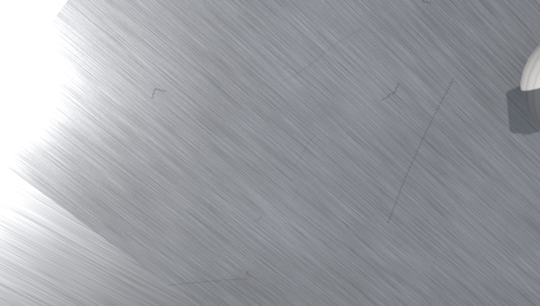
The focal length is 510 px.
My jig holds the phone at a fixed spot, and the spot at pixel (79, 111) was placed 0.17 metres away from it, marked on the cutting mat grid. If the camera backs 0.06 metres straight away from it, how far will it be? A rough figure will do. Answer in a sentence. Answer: Going by the figure you gave, it's 0.23 metres.
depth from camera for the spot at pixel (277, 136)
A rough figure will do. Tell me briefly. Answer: Depth: 0.17 metres.
